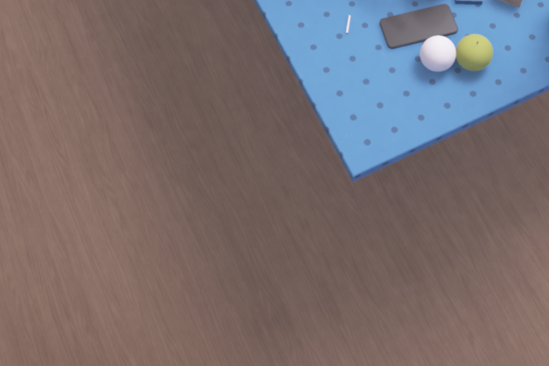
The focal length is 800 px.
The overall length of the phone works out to 14 cm.
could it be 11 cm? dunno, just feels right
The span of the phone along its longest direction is 14 cm.
